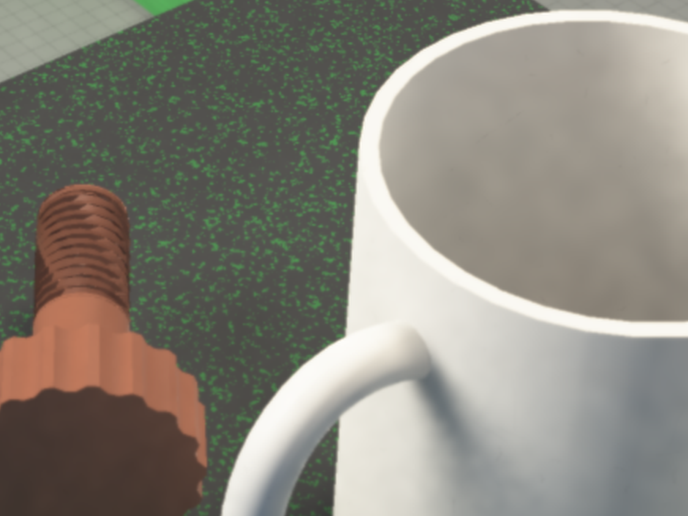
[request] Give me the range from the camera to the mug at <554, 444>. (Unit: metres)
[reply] About 0.372 meters.
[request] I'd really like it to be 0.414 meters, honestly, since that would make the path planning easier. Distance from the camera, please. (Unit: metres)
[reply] About 0.372 meters.
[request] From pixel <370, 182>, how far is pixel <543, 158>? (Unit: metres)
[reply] About 0.067 meters.
